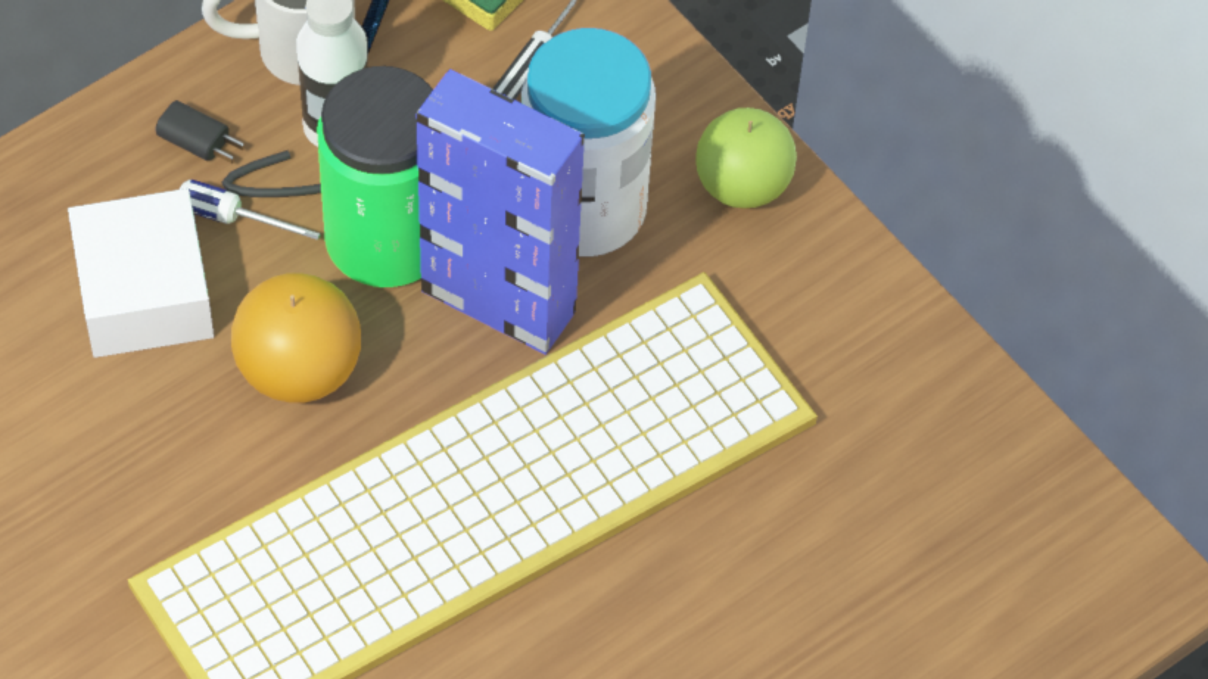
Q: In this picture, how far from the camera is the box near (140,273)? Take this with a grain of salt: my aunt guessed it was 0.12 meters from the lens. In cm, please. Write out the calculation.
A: Physical size ≈ 7.9 cm
Edges: (80, 283), (200, 262)
Size in pixels = √((200 − 80)² + (283 − 262)²) = 122 px
Focal length ≈ 3240 px
Depth = focal length × physical size / size in pixels = 3240 × 7.9 / 122 = 209.8 cm
